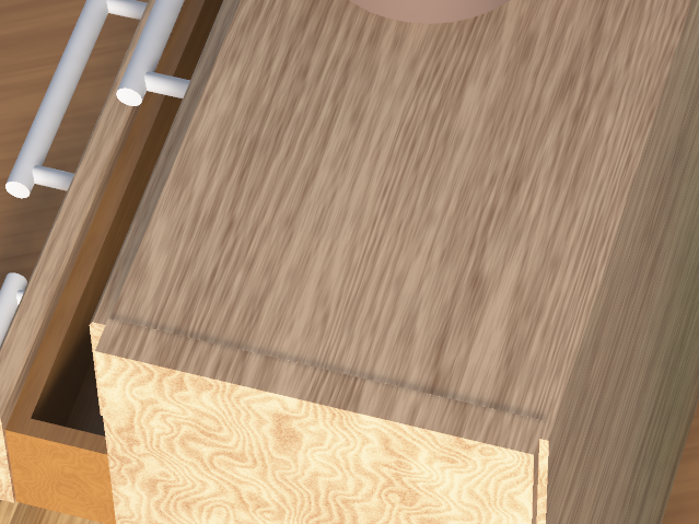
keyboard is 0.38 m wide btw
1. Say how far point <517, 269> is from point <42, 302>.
0.22 m.
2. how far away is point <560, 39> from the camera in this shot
1.55 m.
